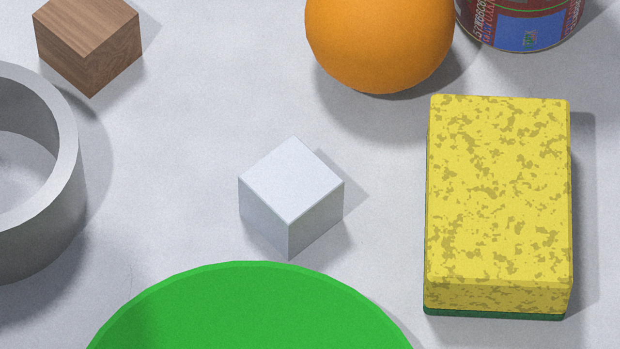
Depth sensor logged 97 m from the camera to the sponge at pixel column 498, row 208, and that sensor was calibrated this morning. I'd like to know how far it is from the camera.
Roughly 97.2 cm. The 97 m figure must have the wrong number or unit.
